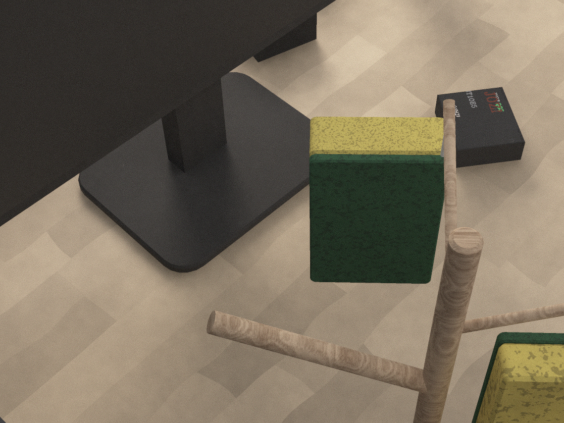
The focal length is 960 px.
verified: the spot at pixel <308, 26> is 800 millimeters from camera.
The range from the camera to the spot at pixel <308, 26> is 800 millimeters.
